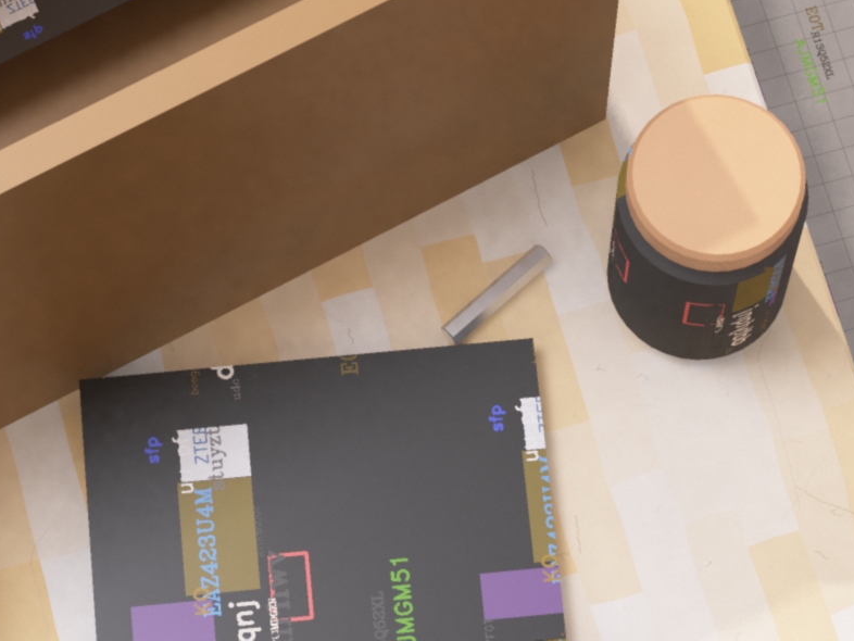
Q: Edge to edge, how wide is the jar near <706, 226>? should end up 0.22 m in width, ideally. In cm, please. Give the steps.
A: Depth ≈ 132.3 cm
Edge pixels: (614, 215), (800, 238)
Size in pixels = √((800 − 614)² + (238 − 215)²) = 187 px
Focal length ≈ 3620 px
True size = depth × size in pixels / focal length = 132.3 × 187 / 3620 = 6.8 cm
